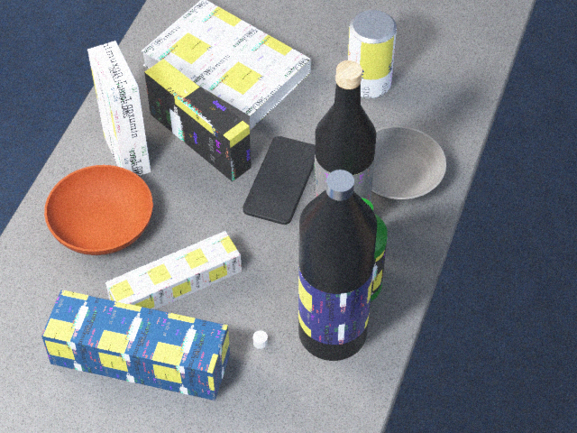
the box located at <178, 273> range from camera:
1.57 m
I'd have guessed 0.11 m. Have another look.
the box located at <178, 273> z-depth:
1.57 m
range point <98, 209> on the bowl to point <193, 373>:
0.33 m
